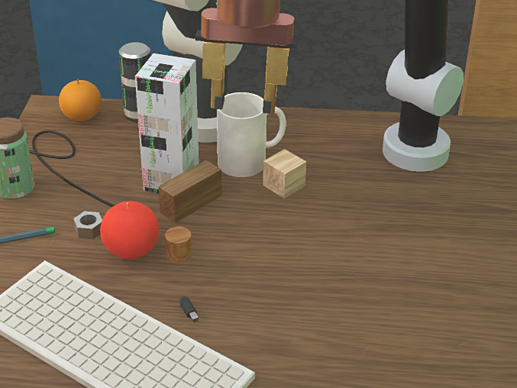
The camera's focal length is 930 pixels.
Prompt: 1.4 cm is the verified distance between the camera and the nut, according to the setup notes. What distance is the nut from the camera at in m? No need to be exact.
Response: About 1.4 m, going by the photo. Is 1.4 cm a typo?

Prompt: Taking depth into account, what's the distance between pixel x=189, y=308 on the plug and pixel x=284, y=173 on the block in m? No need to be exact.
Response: 0.3 m

